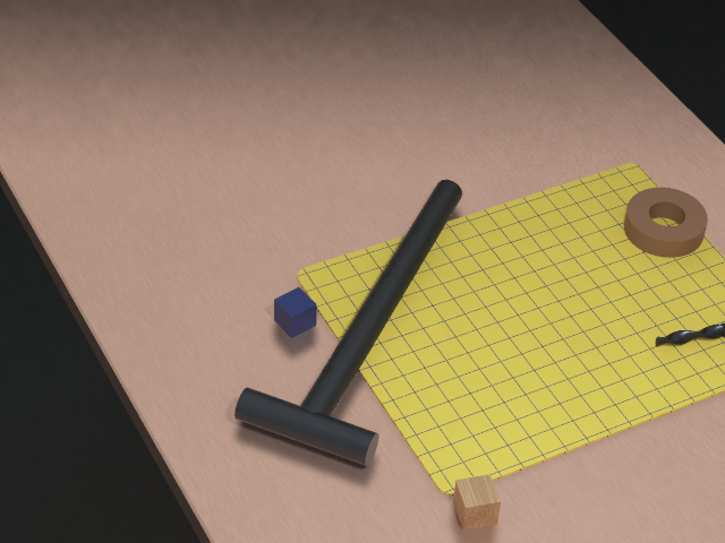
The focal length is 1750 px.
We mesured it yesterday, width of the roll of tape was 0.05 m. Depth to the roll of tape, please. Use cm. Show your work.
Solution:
Physical size ≈ 5.0 cm (given)
Endpoints: (626, 212), (703, 231)
Size in pixels = √((703 − 626)² + (231 − 212)²) = 79 px
Depth = focal length × physical size ÷ size in pixels = 1750 × 5.0 ÷ 79 = 110.8 cm
